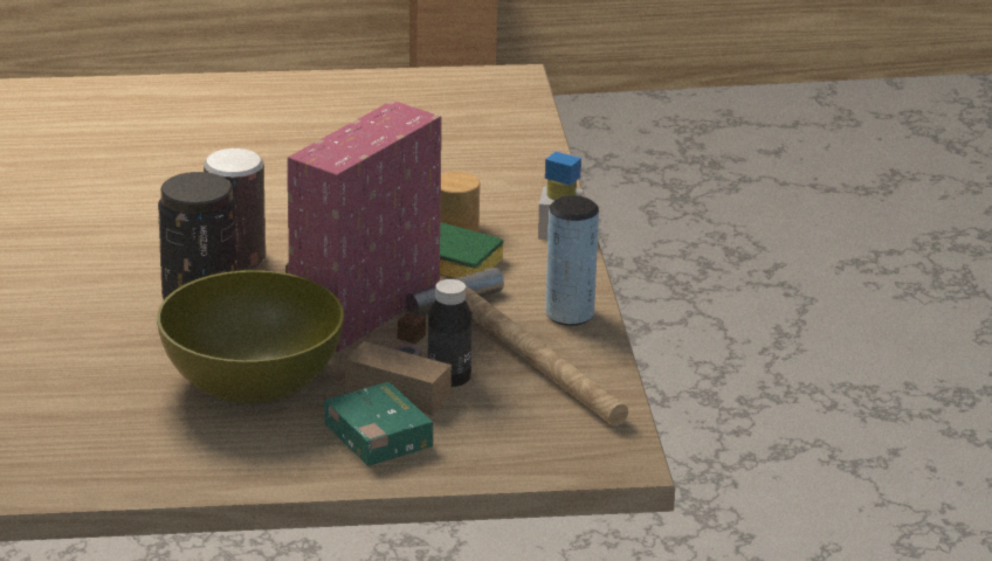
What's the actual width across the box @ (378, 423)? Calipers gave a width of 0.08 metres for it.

The true width of the box @ (378, 423) is 0.08 metres.

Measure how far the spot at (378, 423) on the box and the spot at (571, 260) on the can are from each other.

Going straight from the spot at (378, 423) on the box to the spot at (571, 260) on the can covers 0.29 metres.

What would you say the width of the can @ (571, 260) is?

The true width of the can @ (571, 260) is 0.05 metres.

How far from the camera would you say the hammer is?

The camera is separated from the hammer by 2.62 metres.

